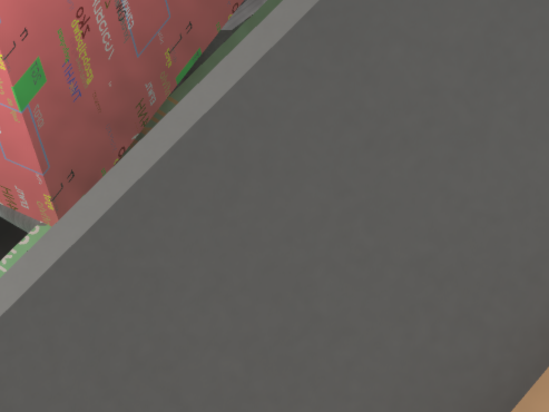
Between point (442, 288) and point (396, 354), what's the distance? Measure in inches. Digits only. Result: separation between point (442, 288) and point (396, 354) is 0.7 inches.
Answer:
0.7
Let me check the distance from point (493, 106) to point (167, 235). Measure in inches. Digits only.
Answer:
4
